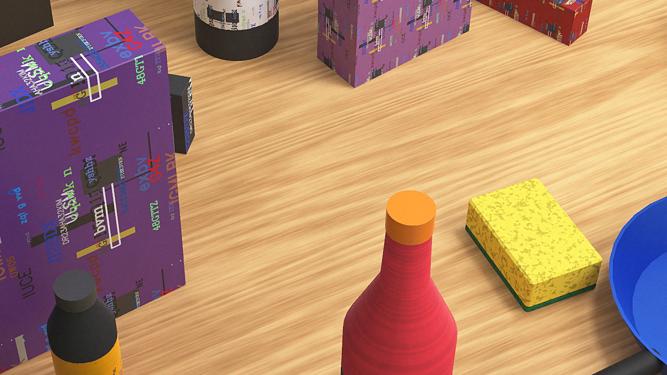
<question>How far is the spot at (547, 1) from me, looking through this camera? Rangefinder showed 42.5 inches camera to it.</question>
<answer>42.5 inches</answer>
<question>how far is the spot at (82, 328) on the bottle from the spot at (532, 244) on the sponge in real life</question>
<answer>about 12.3 inches</answer>
